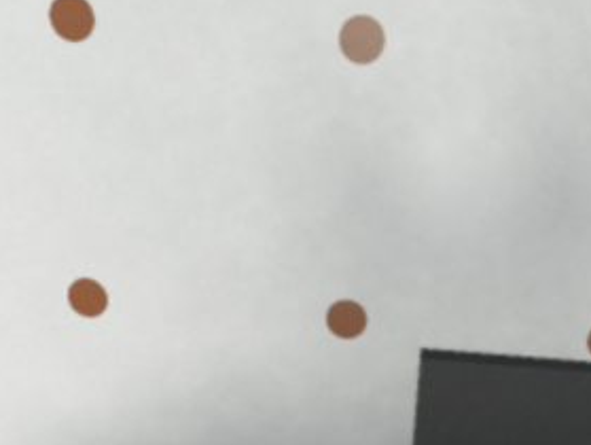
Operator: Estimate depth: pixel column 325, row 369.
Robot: 5 in
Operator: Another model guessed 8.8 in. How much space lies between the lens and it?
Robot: 5 in
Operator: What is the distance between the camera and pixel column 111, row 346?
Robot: 5.2 in
